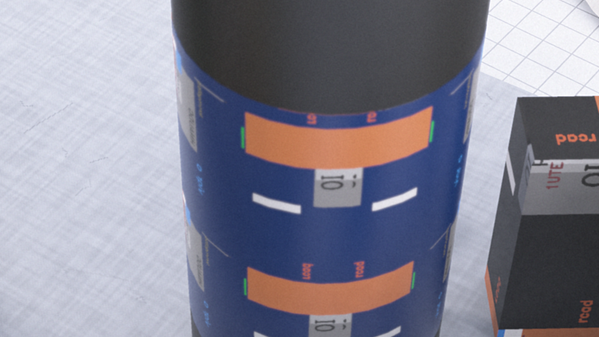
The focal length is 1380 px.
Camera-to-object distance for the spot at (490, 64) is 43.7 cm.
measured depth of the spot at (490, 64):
43.7 cm
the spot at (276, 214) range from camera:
26.9 cm
